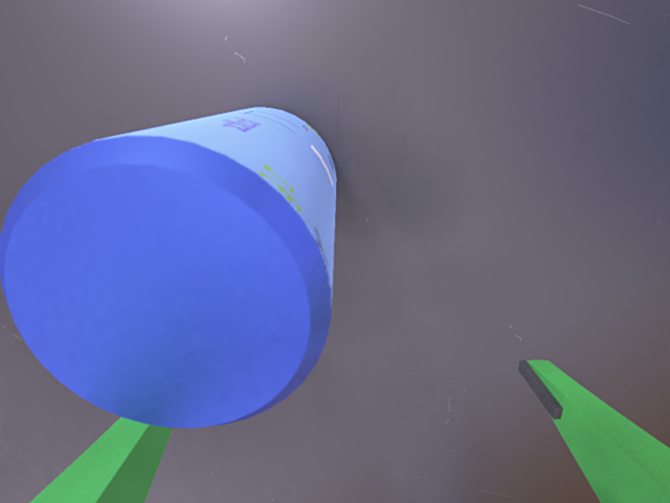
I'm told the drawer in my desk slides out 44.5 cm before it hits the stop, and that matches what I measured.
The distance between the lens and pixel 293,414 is 24.4 cm.
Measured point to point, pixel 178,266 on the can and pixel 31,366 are 23.1 cm apart.
